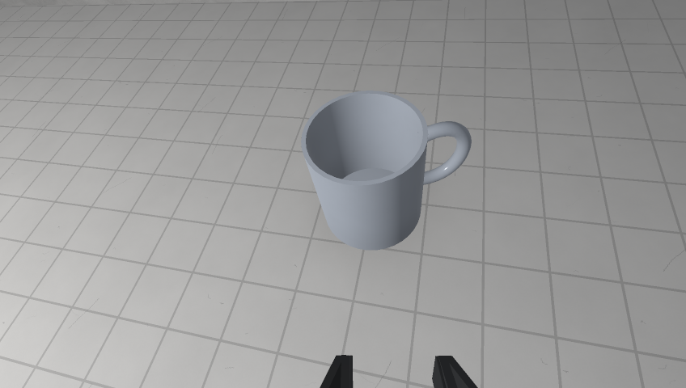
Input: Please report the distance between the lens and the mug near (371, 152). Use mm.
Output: approximately 295 millimetres
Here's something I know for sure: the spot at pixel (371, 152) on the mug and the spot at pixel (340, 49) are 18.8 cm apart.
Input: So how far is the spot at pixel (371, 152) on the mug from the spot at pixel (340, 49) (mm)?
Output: 188 millimetres
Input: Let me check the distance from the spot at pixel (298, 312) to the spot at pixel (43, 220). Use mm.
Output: approximately 270 millimetres
